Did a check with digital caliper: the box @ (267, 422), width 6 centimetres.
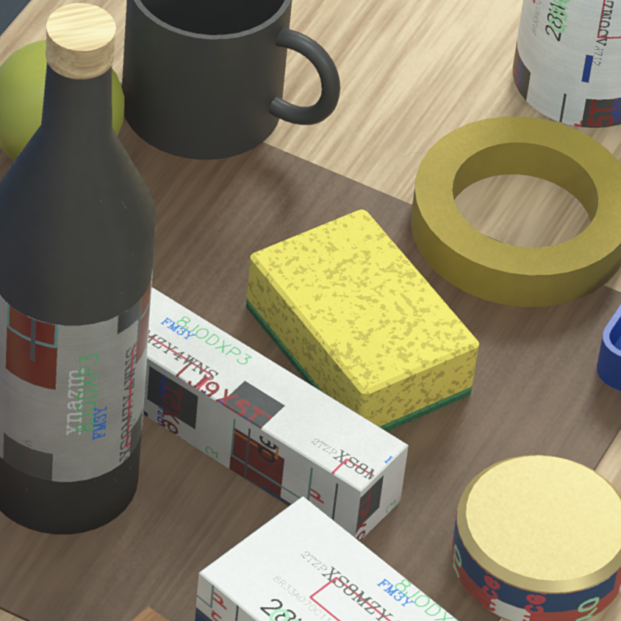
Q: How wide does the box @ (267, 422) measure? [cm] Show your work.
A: Physical size = 6.0 cm (as stated)
Answer: 6.0 cm
